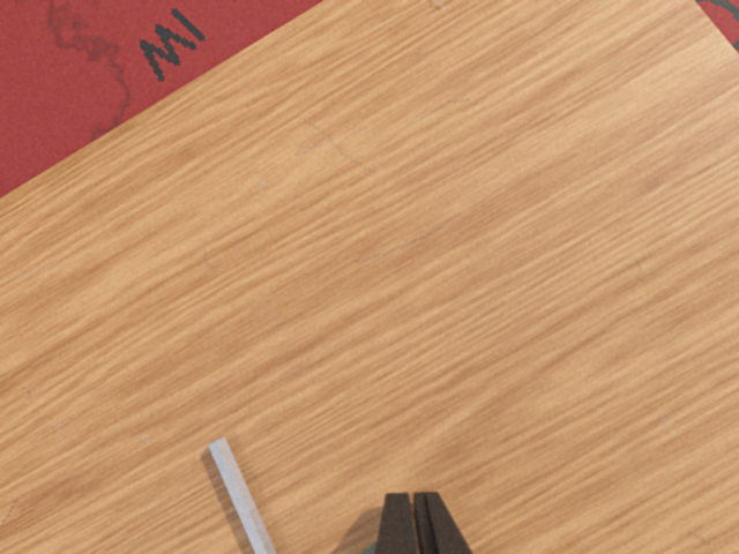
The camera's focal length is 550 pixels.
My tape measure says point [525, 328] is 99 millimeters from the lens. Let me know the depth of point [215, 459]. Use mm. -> 100 millimeters from the camera.
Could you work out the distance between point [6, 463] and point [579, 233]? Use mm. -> Straight line: 120 millimeters.
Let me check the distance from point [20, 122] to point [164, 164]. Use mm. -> Straight line: 38 millimeters.
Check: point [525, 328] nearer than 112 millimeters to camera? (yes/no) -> Yes
